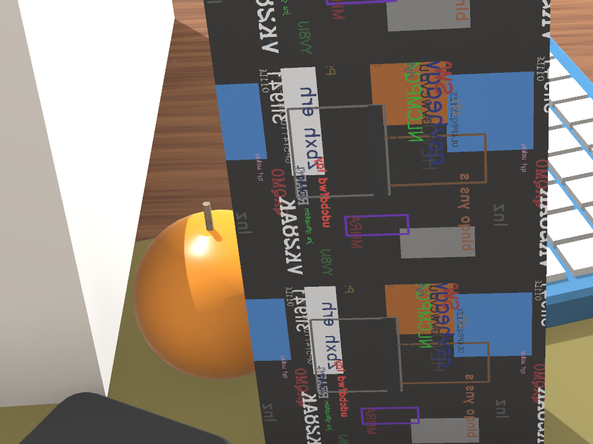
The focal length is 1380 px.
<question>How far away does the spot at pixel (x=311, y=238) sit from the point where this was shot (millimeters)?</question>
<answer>The spot at pixel (x=311, y=238) sits 380 mm from the camera.</answer>
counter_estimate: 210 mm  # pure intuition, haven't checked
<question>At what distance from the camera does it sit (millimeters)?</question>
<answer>The distance from the camera to the spot at pixel (x=311, y=238) is 380 mm.</answer>
